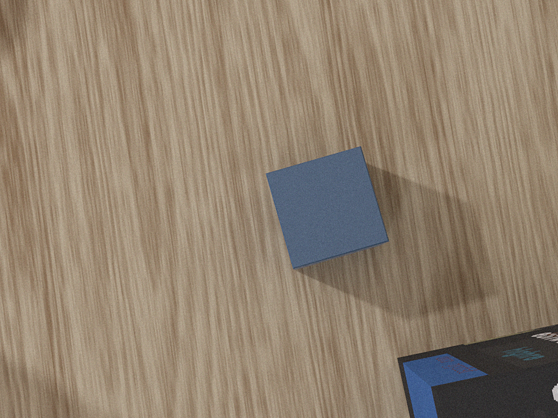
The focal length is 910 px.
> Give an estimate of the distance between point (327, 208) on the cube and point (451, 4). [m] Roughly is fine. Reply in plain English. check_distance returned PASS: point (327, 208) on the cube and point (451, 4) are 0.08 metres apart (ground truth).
It's 0.08 metres, as stated.
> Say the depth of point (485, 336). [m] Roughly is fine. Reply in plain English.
The depth is 0.27 metres.
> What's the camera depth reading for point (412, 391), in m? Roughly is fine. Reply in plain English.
It's 0.24 metres away.
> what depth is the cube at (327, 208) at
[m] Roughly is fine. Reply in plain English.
Depth: 0.25 metres.
